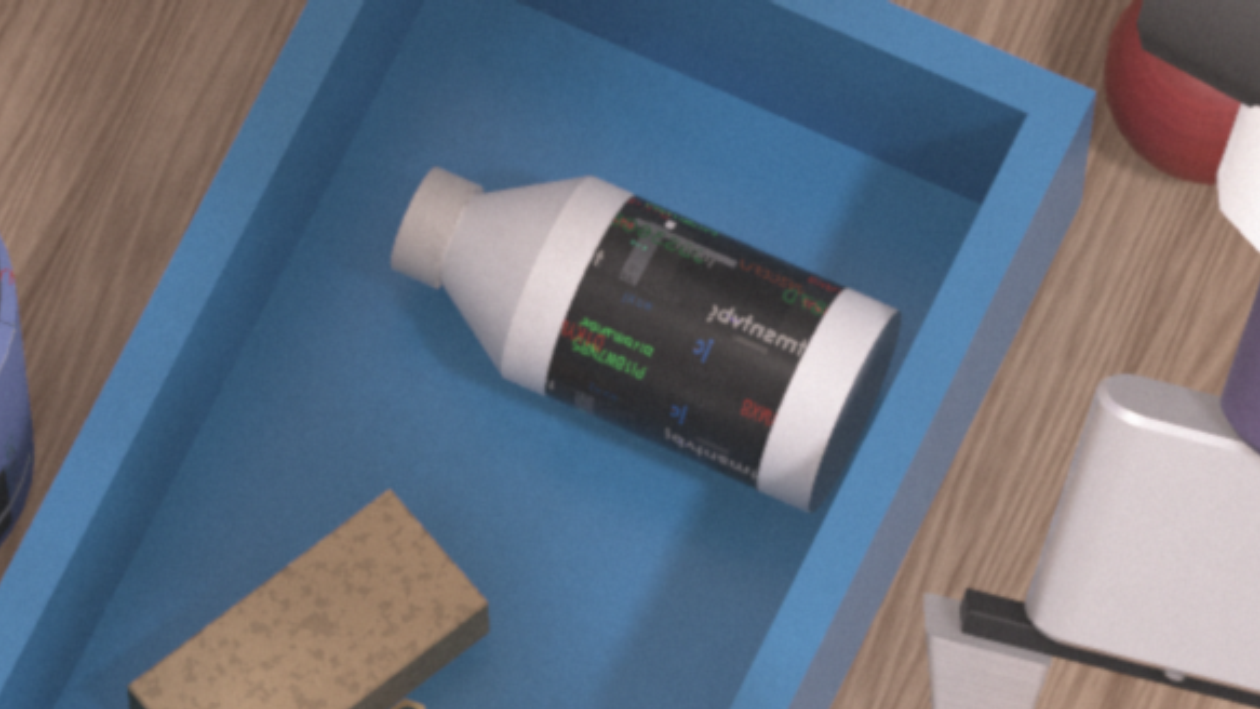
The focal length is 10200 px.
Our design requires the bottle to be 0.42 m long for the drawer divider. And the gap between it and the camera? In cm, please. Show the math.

Actual size ≈ 13.5 cm
Edge pixels: (407, 214), (868, 418)
Apparent size = √((868 − 407)² + (418 − 214)²) = 504 px
Depth = focal length × actual size / apparent size = 10200 × 13.5 / 504 = 273.2 cm
